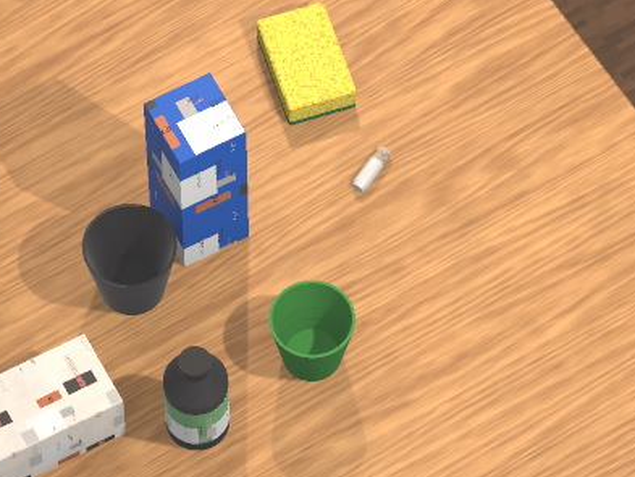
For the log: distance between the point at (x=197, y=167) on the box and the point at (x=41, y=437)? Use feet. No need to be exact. 1
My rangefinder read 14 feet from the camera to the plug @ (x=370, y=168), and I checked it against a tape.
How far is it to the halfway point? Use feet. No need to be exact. 7
